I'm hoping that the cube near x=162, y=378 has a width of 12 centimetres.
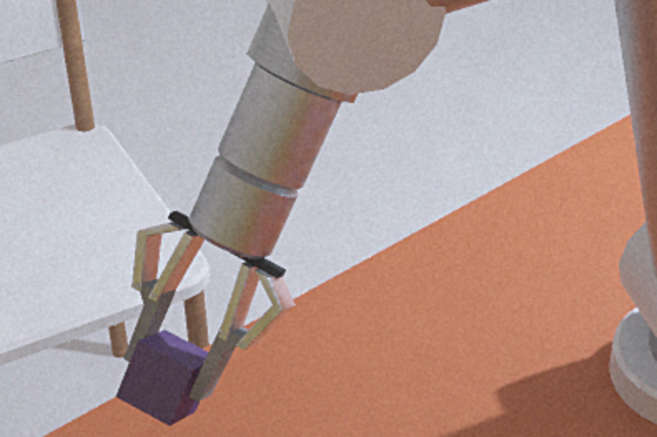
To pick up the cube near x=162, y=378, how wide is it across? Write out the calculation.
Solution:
Depth ≈ 98.7 cm
Endpoints: (130, 359), (190, 389)
Size in pixels = √((190 - 130)² + (389 - 359)²) = 67 px
Focal length ≈ 1410 px
Physical size = depth × size in pixels / focal length = 98.7 × 67 / 1410 = 4.7 cm
